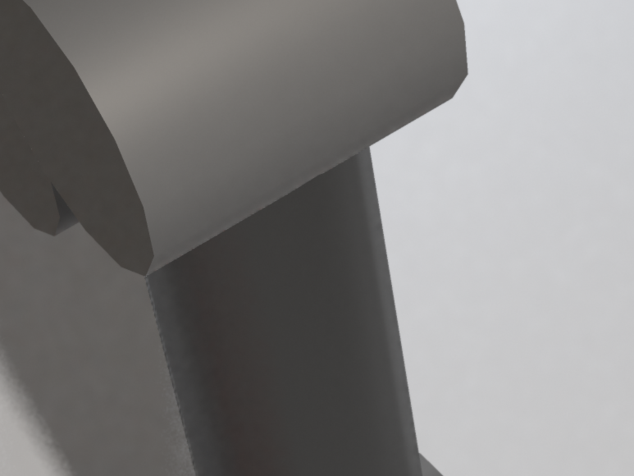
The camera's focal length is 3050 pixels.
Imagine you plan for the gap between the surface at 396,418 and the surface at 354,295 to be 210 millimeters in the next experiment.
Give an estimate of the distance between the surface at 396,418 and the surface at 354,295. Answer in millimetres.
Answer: 82 millimeters
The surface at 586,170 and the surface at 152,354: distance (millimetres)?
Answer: 233 millimeters
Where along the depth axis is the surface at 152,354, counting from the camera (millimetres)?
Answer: 1437 millimeters
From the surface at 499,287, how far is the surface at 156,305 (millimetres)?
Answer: 453 millimeters
